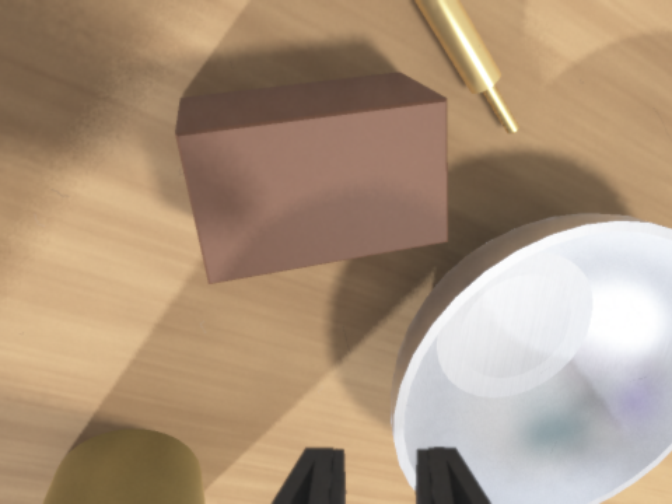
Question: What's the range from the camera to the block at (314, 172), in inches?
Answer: 5.3 inches

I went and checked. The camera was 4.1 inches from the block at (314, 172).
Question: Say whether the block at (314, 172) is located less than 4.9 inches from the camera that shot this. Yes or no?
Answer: Yes

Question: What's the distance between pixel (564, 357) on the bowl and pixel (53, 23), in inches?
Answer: 6 inches

